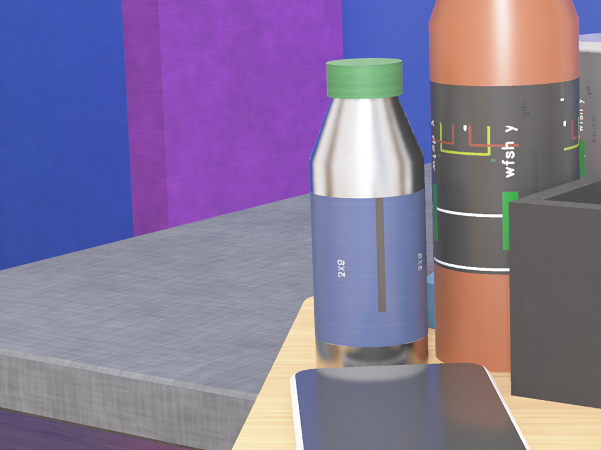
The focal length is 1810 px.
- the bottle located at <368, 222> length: 4.8 inches.
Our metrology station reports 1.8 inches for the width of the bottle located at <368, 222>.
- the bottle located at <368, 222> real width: 1.8 inches.
